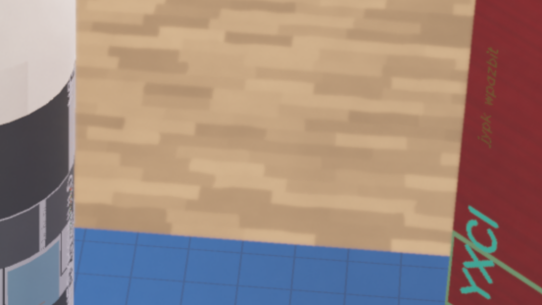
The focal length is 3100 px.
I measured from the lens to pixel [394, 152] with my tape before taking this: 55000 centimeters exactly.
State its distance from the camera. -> I think there's been a mix-up: it looks like 195 centimeters, not 55000 centimeters.
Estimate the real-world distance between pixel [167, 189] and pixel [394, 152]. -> 14.9 centimeters.
